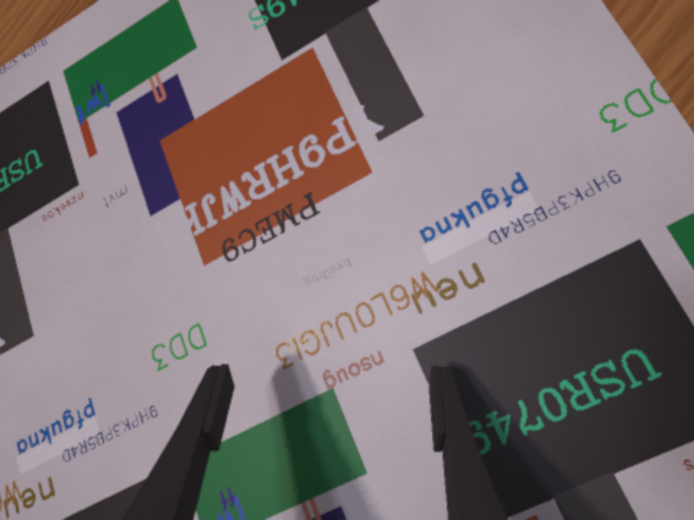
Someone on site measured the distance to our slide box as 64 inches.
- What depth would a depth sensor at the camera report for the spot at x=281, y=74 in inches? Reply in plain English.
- The scene depth at the spot at x=281, y=74 is 6.1 inches.
